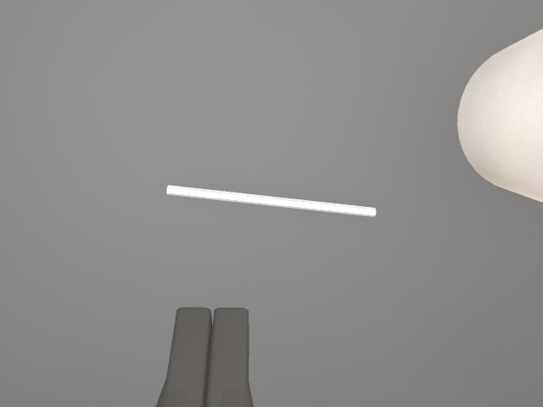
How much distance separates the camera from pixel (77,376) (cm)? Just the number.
16.4
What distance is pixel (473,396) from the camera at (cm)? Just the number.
18
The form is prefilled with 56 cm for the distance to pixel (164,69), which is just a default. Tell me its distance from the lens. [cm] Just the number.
15.5
